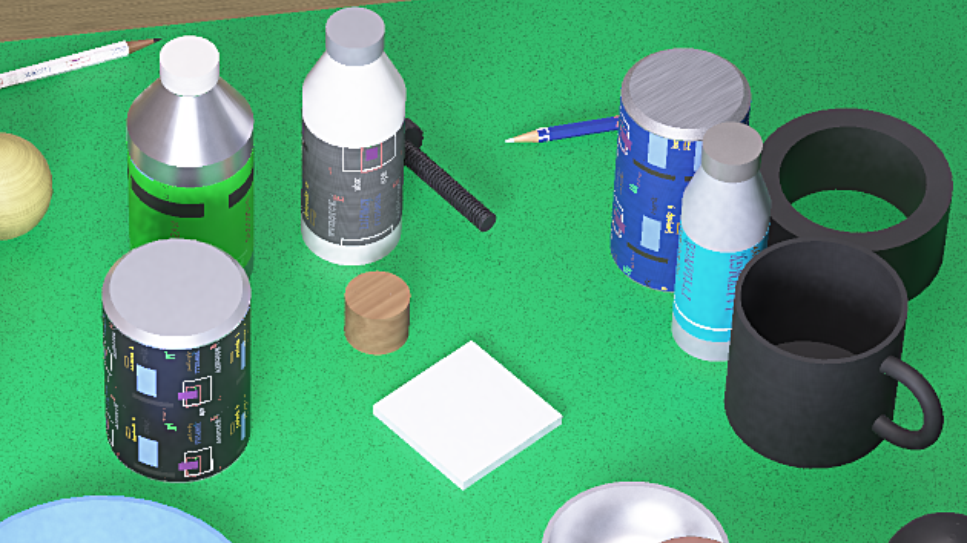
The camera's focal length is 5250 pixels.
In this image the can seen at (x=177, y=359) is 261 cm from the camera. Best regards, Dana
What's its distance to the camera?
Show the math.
Depth ≈ 261.0 cm (your figure)
So the depth is 261.0 cm.
